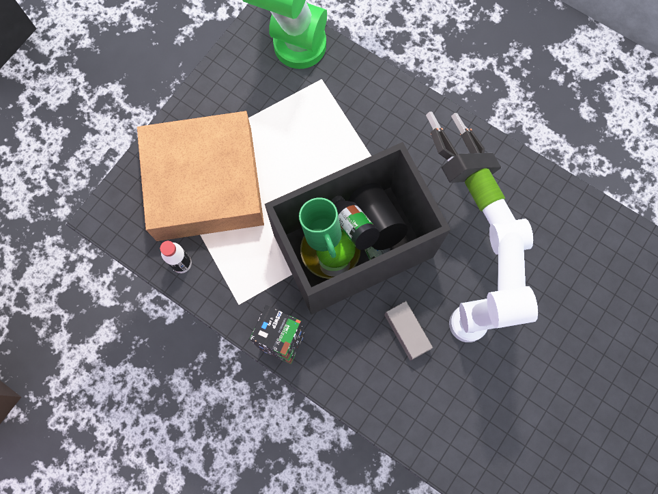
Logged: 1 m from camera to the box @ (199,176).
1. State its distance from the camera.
1 m
